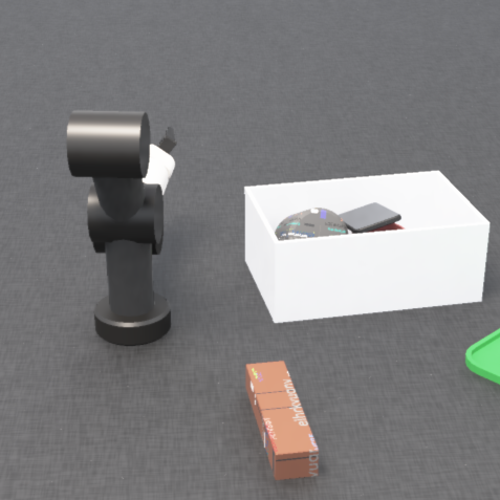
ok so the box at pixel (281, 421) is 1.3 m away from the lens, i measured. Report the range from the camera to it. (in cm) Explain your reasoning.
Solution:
Depth = 130.0 cm (as stated)
So the depth is 130.0 cm.
